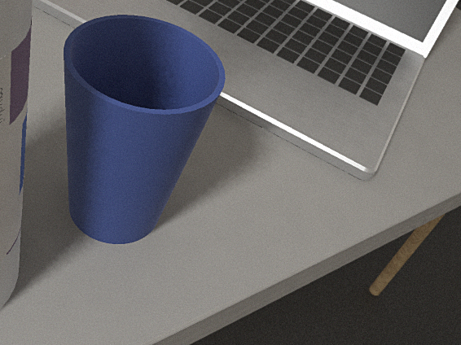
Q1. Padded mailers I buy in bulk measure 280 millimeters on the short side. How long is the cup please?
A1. The true length of the cup, not its pixel size, is 119 millimeters.

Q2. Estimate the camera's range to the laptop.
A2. The laptop is at a depth of 514 millimeters.

